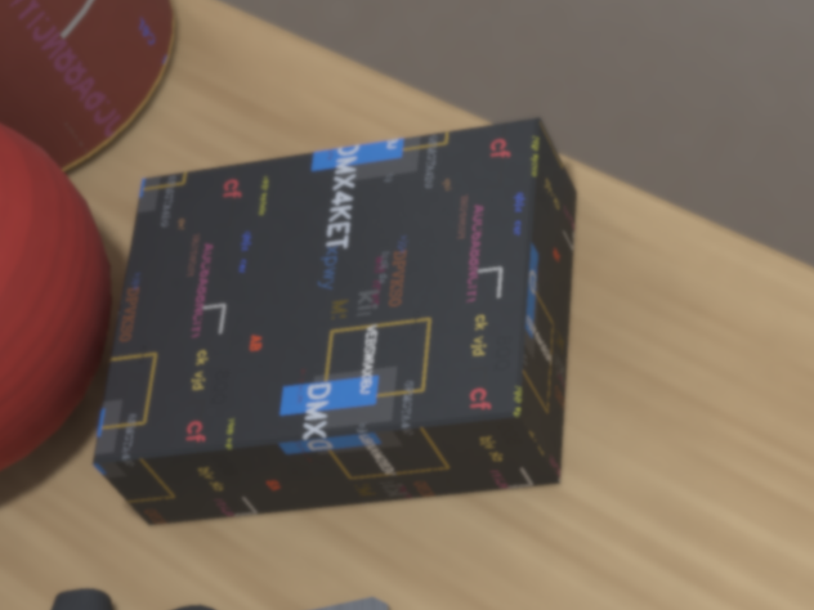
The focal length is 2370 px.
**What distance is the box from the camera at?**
47 cm.

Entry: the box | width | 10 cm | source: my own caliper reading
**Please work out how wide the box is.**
10 cm.

